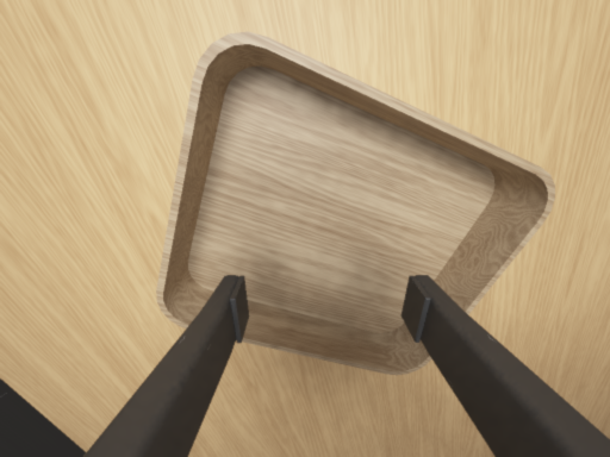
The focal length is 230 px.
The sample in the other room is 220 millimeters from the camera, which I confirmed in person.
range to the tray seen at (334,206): 161 millimeters.
